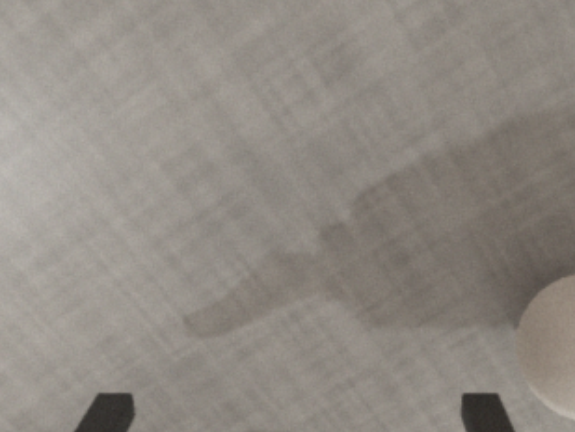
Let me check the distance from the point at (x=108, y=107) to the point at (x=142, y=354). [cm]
7.8

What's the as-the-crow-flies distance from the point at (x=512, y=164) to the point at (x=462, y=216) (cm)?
2

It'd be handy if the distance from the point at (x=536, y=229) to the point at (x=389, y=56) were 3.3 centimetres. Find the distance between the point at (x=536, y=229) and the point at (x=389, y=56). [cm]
6.7

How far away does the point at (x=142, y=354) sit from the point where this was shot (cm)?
21

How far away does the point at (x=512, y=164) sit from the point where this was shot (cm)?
18.6

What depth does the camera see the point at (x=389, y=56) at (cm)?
17.8

